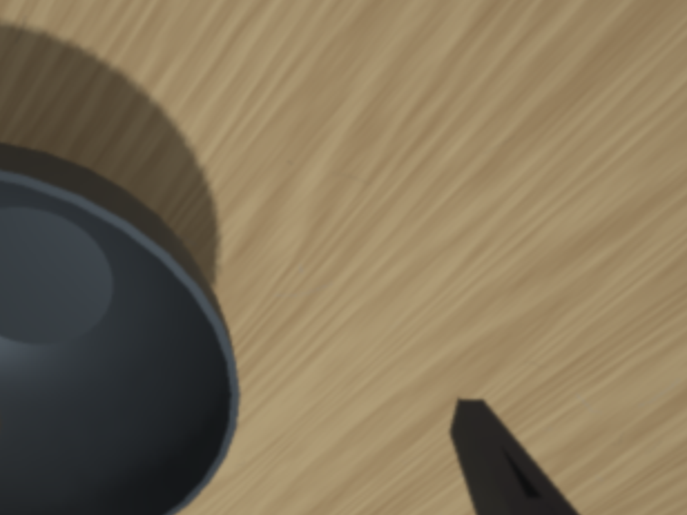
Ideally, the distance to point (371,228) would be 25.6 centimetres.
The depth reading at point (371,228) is 29.9 centimetres.
